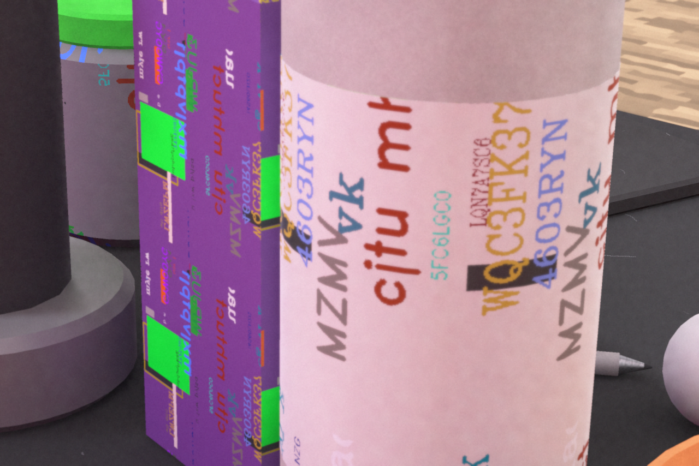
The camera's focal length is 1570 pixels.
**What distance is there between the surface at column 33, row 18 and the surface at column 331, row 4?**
Somewhere around 0.175 m.

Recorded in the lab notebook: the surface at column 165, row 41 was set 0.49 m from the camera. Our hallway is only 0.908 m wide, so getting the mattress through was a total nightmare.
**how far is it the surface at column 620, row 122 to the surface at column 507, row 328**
It comes to 0.495 m.

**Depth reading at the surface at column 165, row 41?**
It's 0.49 m.

